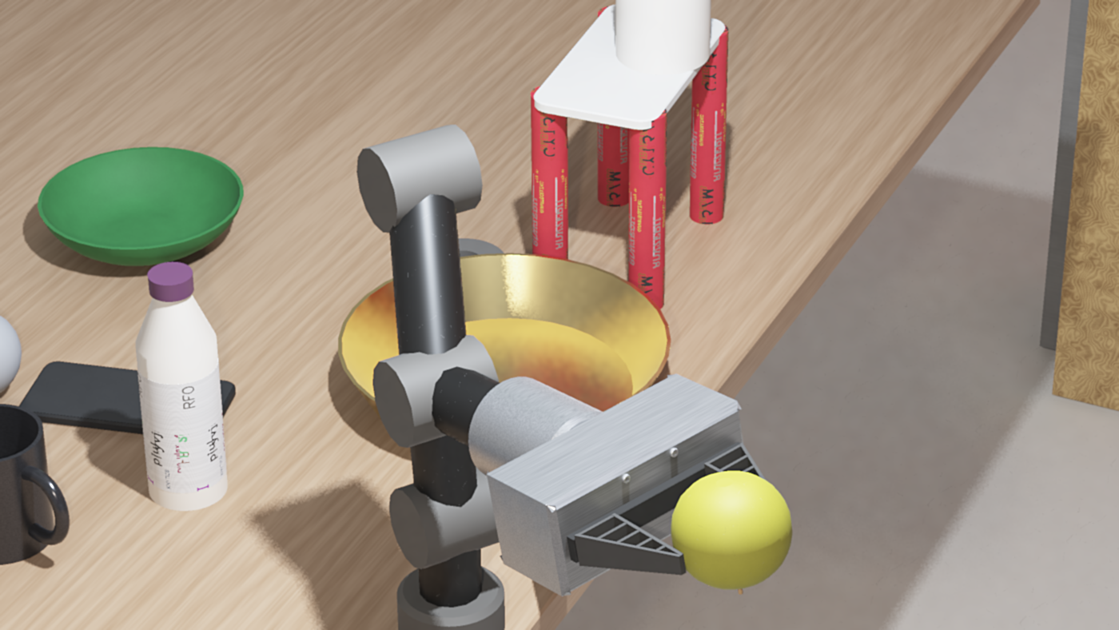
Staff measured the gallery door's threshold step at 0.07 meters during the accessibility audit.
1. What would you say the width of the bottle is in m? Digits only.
0.05
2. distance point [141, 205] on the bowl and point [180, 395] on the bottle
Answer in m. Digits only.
0.43
